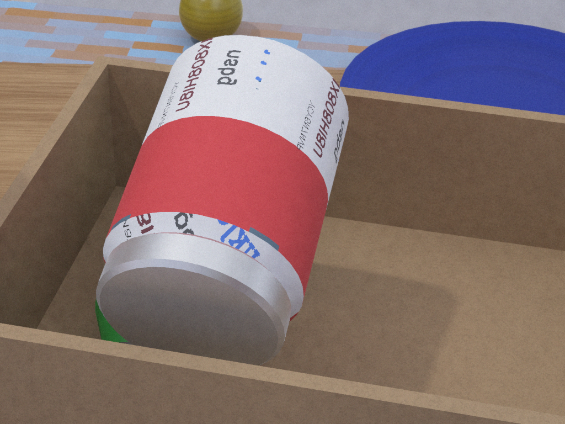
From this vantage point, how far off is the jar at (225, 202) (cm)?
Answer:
42 cm
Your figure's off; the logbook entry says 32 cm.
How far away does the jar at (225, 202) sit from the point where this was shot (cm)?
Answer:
32 cm
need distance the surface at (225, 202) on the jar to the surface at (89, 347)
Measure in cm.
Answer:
5 cm
